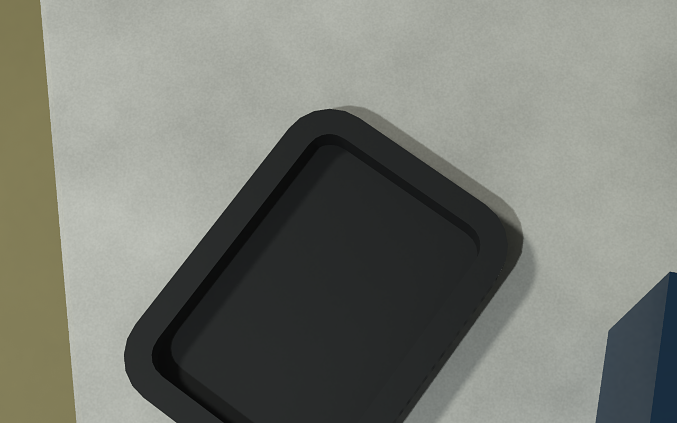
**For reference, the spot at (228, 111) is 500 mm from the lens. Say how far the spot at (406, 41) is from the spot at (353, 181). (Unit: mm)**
62

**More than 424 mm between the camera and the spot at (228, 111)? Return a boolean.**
true

